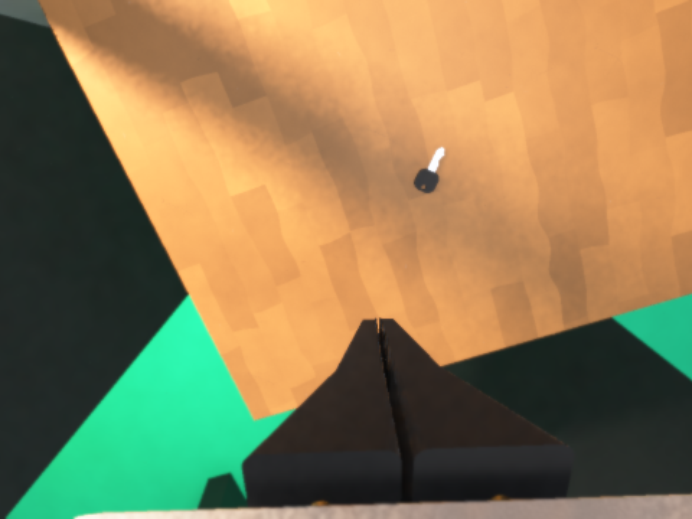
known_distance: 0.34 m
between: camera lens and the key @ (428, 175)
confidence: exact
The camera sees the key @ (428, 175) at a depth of 0.34 m.
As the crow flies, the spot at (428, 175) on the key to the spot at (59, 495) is 1.85 m.
